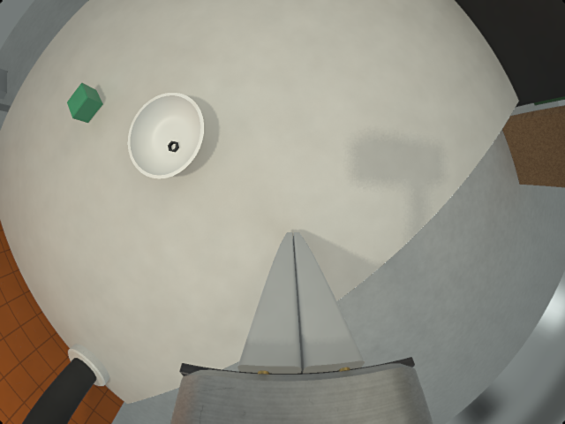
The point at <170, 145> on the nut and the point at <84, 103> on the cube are 128 mm apart.
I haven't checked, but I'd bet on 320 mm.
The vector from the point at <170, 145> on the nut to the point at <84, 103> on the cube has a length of 128 mm.
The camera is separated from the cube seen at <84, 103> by 146 mm.
